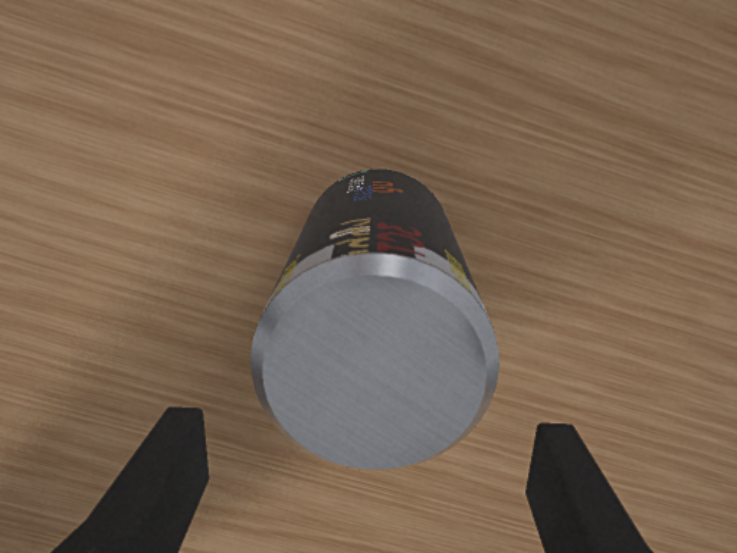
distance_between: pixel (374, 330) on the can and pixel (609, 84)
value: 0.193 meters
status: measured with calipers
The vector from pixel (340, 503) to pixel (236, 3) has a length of 0.305 meters.
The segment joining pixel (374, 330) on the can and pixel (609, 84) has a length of 0.193 meters.
